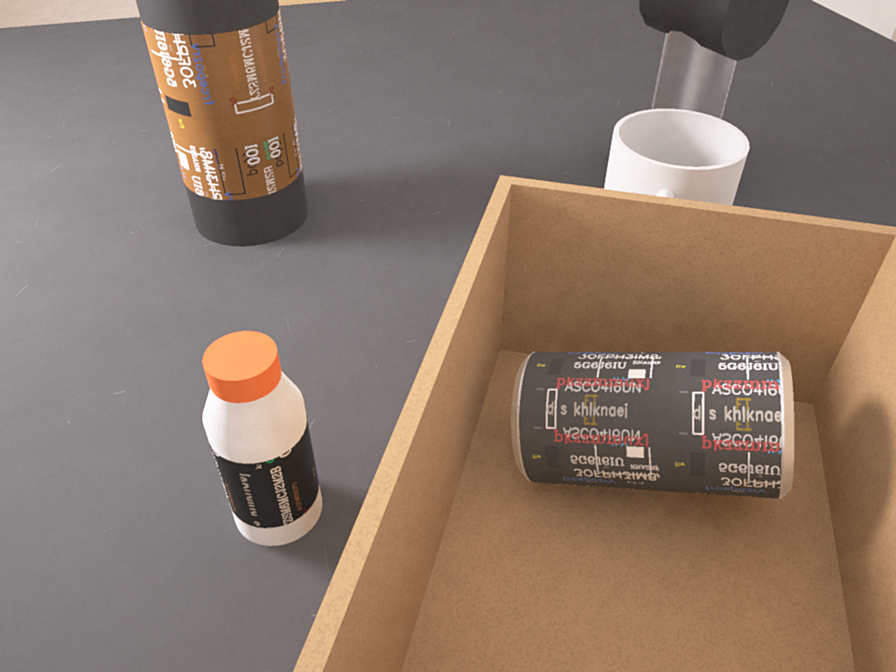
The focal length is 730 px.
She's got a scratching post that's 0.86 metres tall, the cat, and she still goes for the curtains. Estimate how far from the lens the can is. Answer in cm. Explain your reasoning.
Physical size ≈ 6.3 cm
Opposite edges: (652, 352), (652, 490)
Apparent size = 490 - 352 = 138 px
Depth = focal length · physical size / apparent size = 730 · 6.3 / 138 = 33.3 cm
